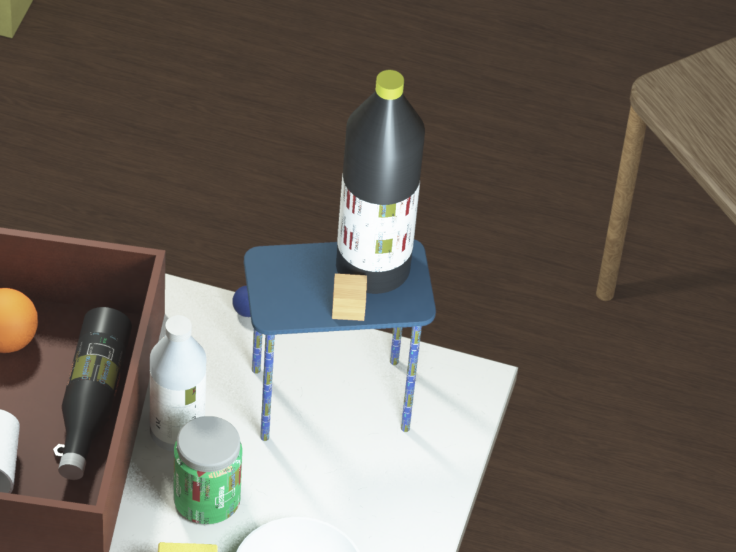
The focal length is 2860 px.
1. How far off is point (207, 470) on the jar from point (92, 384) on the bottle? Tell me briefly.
About 0.22 m.
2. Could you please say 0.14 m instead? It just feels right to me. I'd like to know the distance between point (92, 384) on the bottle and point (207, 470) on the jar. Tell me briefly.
approx 0.22 m
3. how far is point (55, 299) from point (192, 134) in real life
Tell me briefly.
About 1.14 m apart.
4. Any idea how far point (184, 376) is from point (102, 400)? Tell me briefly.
Around 0.13 m.
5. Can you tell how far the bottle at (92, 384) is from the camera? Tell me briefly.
Depth: 3.42 m.
